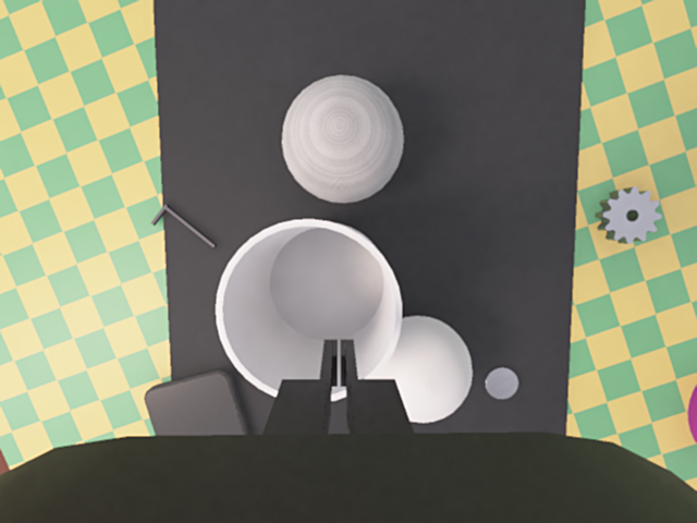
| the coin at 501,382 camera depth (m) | 0.28 |
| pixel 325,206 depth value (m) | 0.28 |
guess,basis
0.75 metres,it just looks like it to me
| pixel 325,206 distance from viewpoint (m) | 0.28 |
